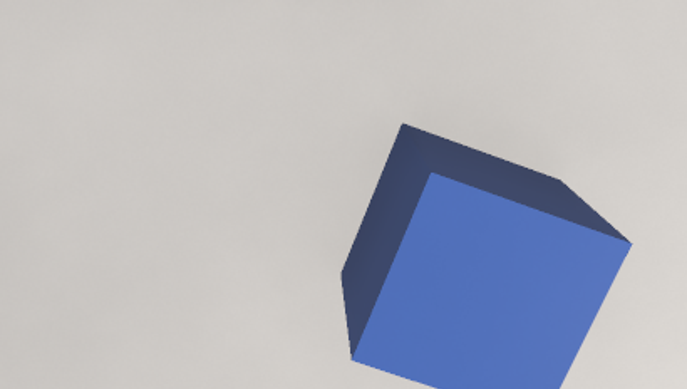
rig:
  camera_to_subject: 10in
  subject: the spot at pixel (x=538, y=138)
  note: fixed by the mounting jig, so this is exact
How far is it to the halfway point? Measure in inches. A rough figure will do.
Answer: That would be 5in.
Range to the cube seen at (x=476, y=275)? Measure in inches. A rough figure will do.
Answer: It's 8in away.
